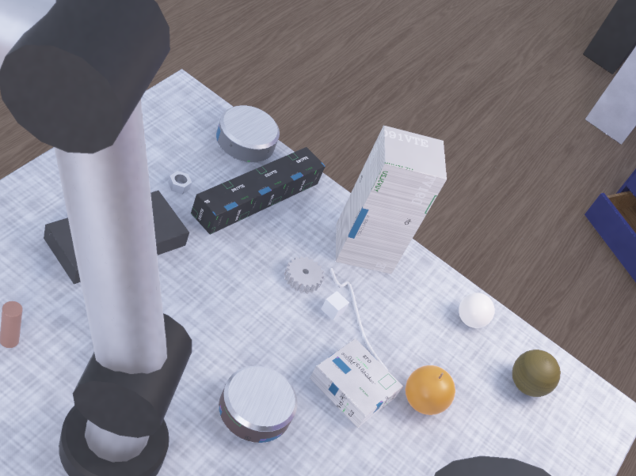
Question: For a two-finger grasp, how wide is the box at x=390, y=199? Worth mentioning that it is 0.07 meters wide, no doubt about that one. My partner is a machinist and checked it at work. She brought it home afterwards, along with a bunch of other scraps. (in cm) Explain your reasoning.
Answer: True span = 7.0 cm (your figure)
No estimate is needed, so the answer is 7.0 cm.
